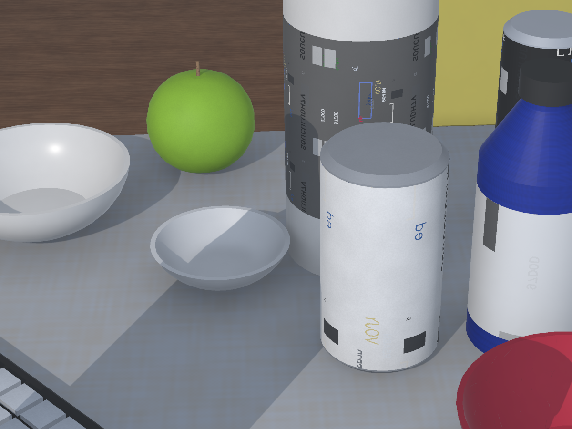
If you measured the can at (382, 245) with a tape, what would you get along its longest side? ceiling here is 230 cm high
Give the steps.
Distance ≈ 65.6 cm
Edge pixels: (384, 122), (384, 372)
Size in pixels = 372 - 122 = 250 px
Focal length ≈ 1240 px
Physical size = distance * size in pixels / focal length = 65.6 * 250 / 1240 = 13.2 cm
